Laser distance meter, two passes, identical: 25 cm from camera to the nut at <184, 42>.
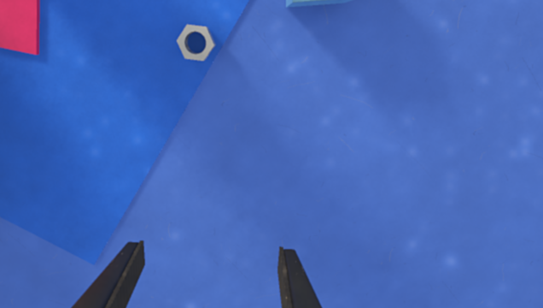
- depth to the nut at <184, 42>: 25 cm
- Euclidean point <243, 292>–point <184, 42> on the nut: 23.7 cm
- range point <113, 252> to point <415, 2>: 32.9 cm
